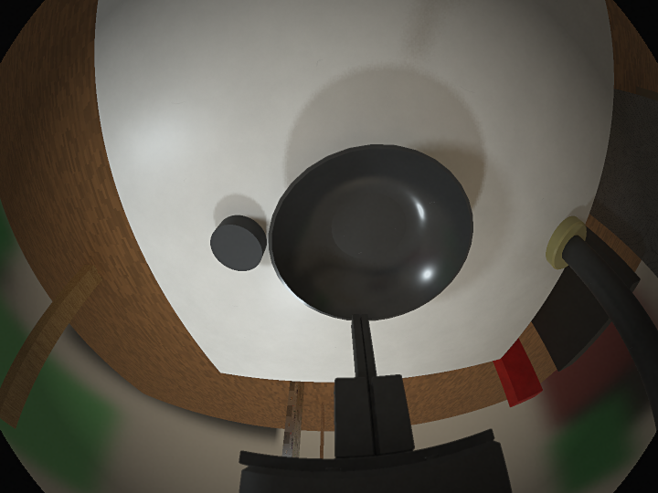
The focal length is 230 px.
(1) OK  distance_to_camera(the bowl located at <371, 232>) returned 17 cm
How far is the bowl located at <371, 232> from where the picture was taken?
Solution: 17 cm
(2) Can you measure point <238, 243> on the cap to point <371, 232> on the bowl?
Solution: 9.8 cm
